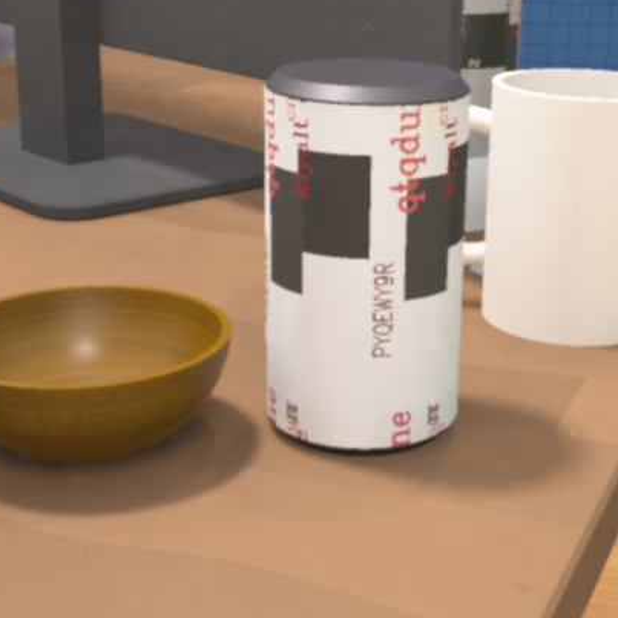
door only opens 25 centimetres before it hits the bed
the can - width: 6 centimetres
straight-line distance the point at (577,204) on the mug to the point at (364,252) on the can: 14 centimetres
